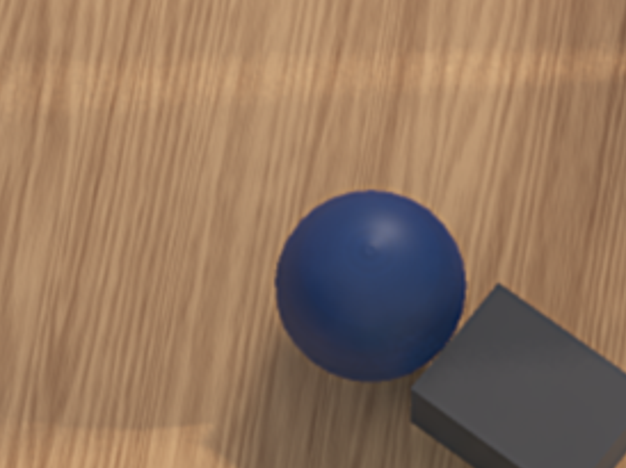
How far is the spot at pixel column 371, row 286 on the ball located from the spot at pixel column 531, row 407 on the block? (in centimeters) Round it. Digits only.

6

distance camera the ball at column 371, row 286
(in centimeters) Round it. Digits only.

119

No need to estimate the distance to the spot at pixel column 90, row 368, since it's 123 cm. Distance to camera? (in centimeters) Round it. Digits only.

123

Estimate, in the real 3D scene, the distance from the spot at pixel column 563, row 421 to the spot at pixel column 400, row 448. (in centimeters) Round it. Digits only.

5

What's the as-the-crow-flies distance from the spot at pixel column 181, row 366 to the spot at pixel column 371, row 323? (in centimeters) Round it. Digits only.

7

